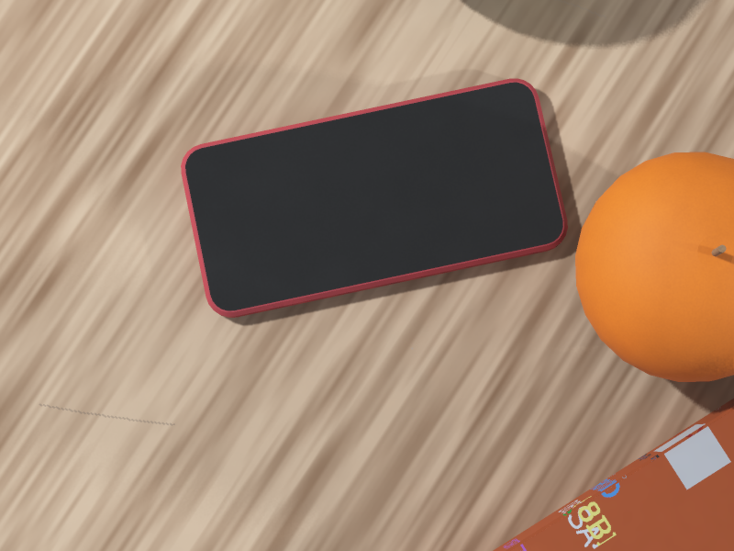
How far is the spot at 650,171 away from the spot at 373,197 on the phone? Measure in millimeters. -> about 110 millimetres
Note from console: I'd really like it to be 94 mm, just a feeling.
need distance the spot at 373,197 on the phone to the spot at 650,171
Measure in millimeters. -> about 110 millimetres
